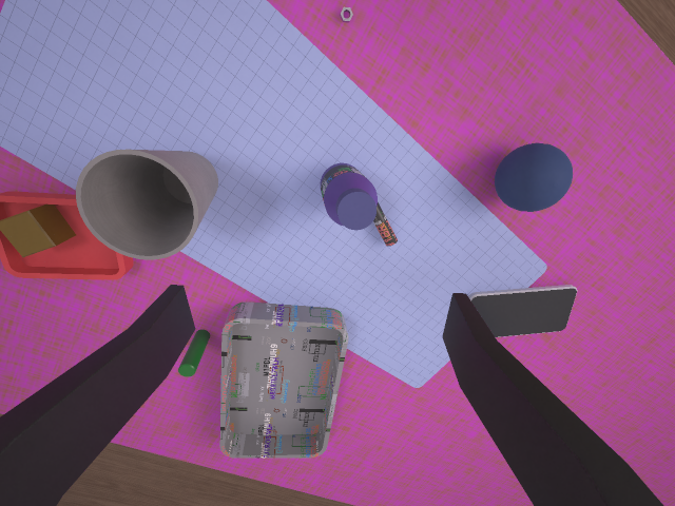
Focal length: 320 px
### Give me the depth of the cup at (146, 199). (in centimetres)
27.7 centimetres

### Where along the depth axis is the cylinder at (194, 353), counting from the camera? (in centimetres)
34.6 centimetres

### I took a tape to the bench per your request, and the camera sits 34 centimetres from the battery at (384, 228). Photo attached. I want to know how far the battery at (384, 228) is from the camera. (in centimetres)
34 centimetres

